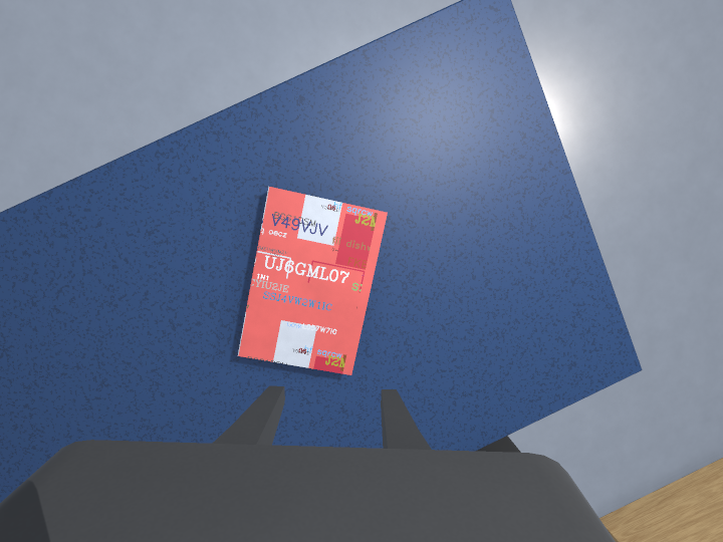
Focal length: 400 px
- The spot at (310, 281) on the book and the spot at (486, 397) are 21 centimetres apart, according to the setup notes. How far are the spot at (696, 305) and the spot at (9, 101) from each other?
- 155 centimetres.
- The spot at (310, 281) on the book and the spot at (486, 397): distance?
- 21 centimetres.
